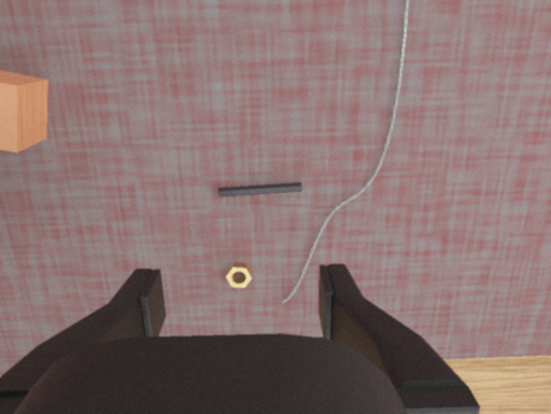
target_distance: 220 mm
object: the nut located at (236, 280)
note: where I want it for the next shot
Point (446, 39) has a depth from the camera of 334 mm.
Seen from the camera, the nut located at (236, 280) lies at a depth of 395 mm.
